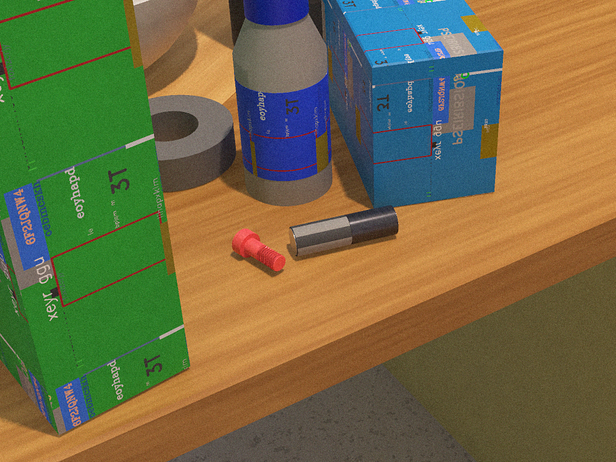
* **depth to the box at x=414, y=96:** 483 mm
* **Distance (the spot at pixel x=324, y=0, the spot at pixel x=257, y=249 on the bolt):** 163 mm
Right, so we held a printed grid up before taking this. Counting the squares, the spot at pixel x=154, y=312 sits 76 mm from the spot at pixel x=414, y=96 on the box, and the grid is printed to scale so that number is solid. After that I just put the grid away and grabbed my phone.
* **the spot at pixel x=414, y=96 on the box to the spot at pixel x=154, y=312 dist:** 76 mm
